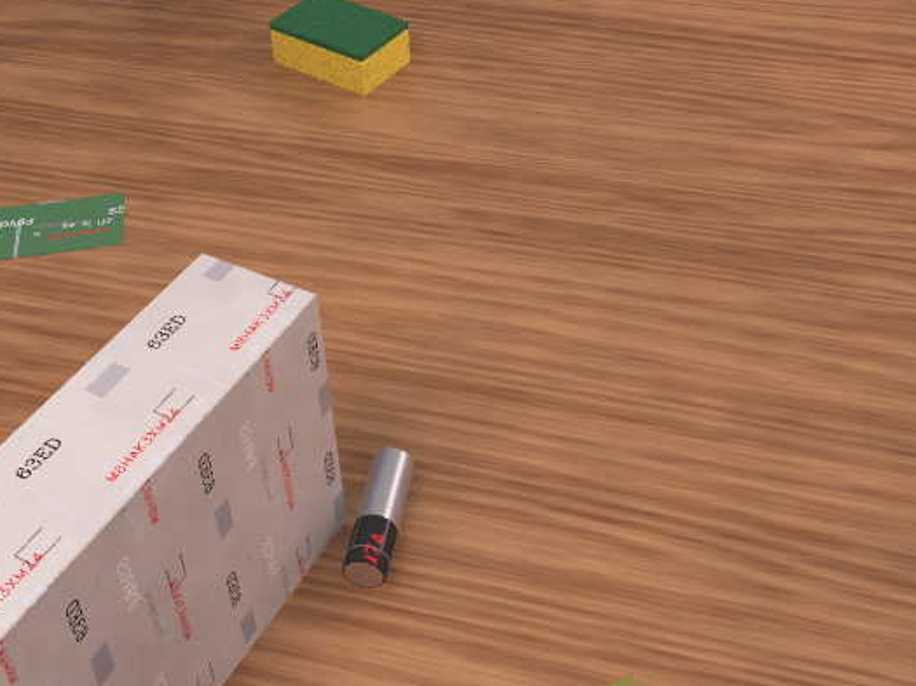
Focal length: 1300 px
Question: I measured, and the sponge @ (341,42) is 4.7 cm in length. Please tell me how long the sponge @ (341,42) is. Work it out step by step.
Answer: Physical size = 4.7 cm (your figure)
So the length is 4.7 cm.
